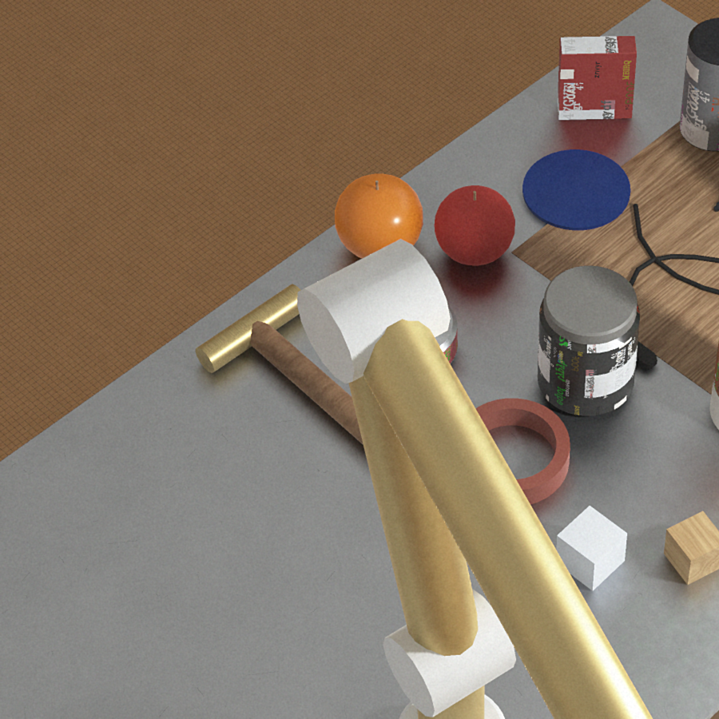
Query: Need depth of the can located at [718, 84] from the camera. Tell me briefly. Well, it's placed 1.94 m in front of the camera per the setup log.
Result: The camera is 1.94 m from the can located at [718, 84].
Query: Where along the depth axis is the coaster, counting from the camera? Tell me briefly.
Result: That's 1.98 m.
